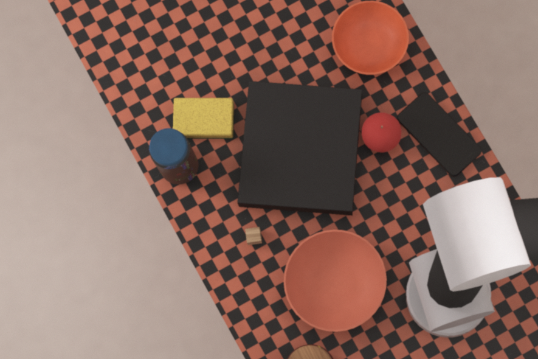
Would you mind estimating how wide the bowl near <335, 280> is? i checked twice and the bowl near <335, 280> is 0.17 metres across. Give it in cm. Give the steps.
Physical size = 17.0 cm, as given
There's nothing to calculate: the width is 17.0 cm.
